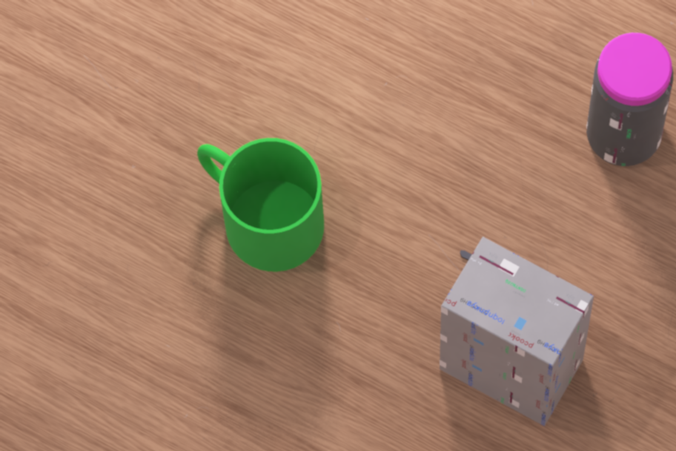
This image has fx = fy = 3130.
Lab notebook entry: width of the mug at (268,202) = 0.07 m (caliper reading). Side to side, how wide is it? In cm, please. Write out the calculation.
Actual span = 7.0 cm (given)
There's nothing to calculate: the width is 7.0 cm.
